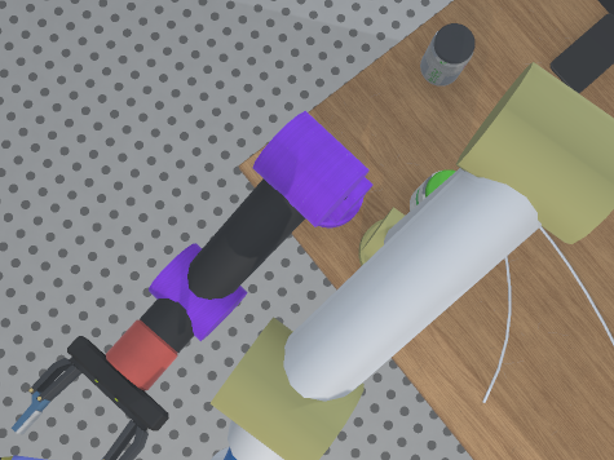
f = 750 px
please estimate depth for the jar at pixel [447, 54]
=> 1123 mm
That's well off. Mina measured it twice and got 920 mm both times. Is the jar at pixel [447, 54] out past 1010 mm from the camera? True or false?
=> False
